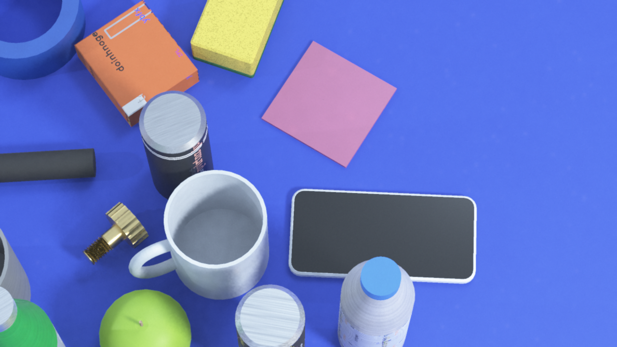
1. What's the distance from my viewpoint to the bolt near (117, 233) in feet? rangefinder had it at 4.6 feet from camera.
4.6 feet.
